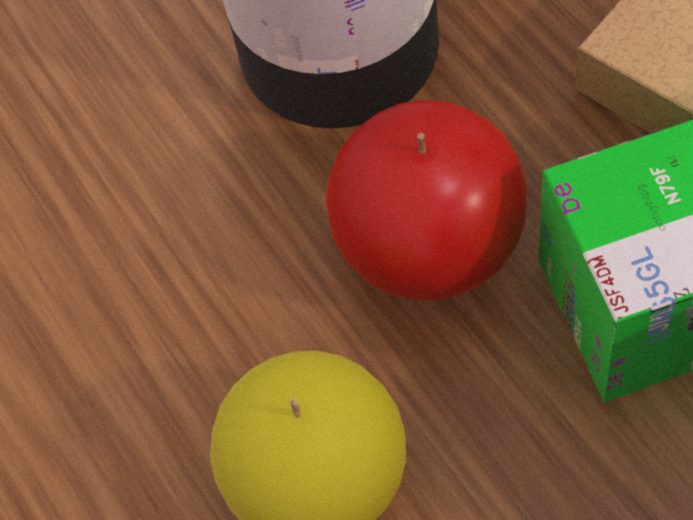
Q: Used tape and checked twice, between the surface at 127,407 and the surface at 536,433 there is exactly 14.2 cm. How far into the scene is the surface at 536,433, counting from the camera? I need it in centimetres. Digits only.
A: 50.5
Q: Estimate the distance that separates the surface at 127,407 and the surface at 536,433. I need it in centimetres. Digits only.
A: 14.2
